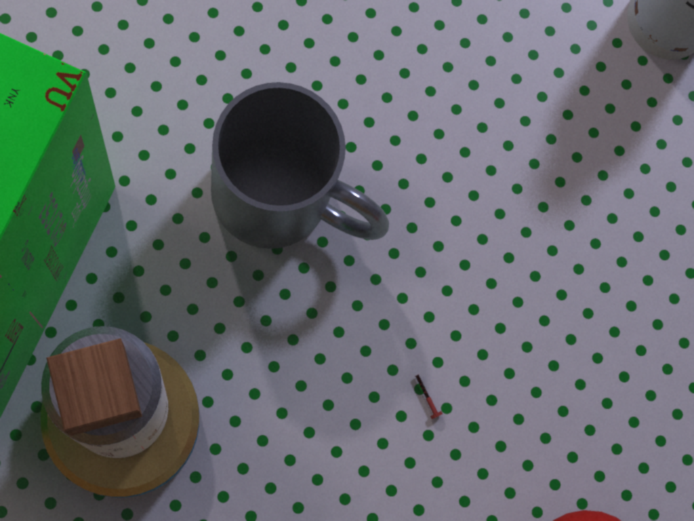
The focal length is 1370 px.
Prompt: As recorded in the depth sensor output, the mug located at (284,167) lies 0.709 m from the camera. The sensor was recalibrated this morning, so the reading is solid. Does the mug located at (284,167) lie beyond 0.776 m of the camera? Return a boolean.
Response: False

